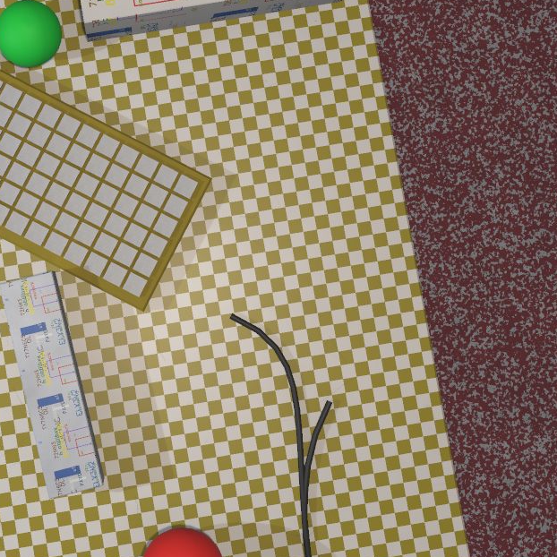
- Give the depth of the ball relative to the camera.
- approx. 0.772 m
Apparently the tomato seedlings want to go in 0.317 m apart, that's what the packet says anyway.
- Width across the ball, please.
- approx. 0.055 m
